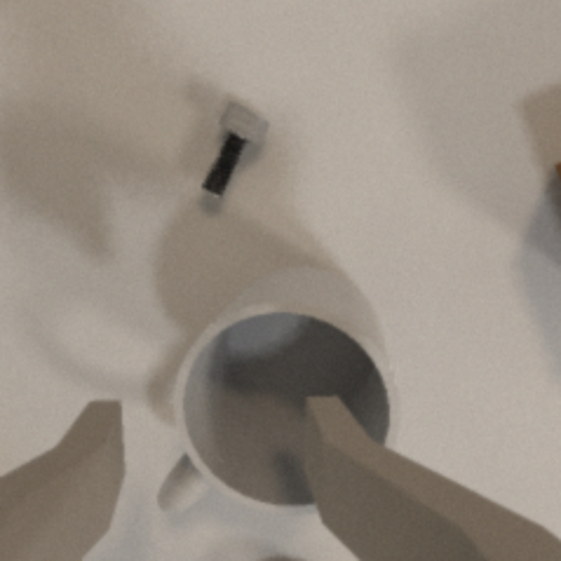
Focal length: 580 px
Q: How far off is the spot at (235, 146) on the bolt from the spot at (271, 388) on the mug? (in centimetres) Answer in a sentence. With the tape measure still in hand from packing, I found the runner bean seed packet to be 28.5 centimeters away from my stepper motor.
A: That's roughly 9.9 cm.
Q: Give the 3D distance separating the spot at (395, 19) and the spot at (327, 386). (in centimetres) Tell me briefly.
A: 14 cm or so.
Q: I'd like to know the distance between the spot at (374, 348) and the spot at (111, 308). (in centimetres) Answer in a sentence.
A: That's roughly 13.3 cm.
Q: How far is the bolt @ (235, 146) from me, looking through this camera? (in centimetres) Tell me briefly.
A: Depth: 22.2 cm.
